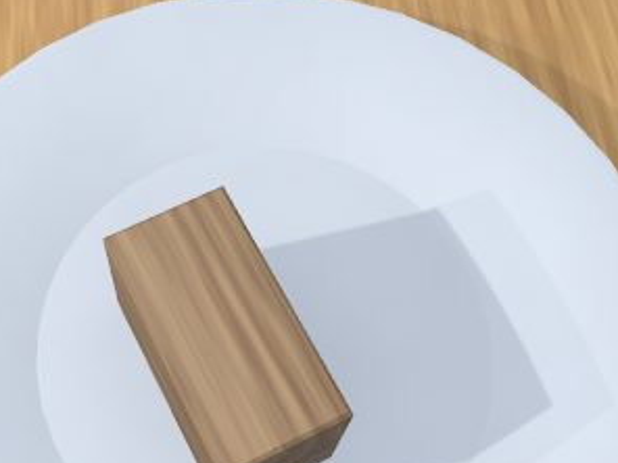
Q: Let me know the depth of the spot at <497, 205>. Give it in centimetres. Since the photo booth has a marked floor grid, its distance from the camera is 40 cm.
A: 40 cm
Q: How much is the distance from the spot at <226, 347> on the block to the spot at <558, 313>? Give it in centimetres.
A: 14.5 cm
